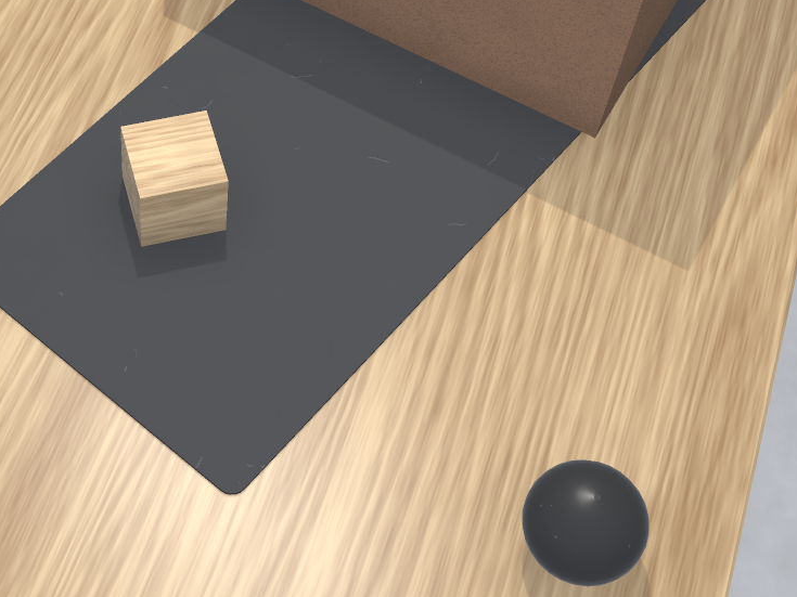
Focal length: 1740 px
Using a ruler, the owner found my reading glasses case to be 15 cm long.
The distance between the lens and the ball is 84.5 cm.
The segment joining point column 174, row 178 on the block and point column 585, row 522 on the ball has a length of 28.6 cm.
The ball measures 6 cm across.
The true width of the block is 5.6 cm.
